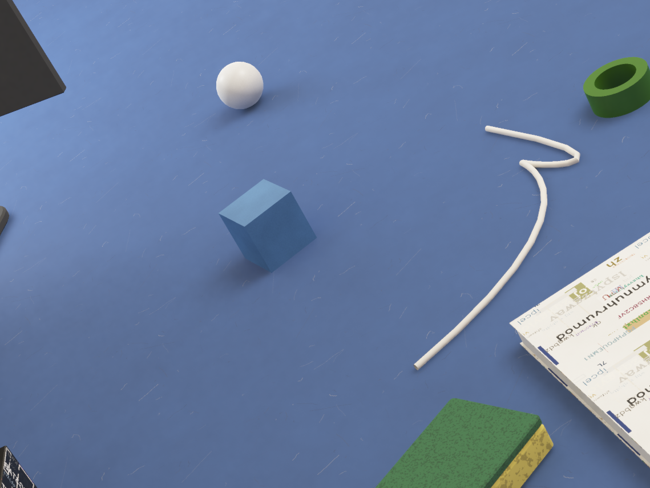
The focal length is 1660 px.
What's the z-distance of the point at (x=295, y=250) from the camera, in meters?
The distance from the camera to the point at (x=295, y=250) is 1.253 m.

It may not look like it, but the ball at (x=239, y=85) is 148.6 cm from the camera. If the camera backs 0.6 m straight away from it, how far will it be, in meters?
That comes to 2.086 m.

